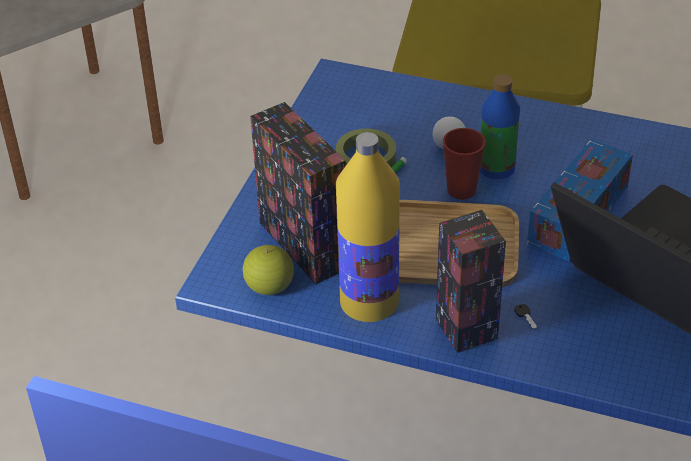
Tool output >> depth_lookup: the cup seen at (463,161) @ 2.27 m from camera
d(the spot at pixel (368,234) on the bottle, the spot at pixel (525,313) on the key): 0.31 m
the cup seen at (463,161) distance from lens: 2.27 m
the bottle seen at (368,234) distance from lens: 2 m
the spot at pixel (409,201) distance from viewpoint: 2.32 m
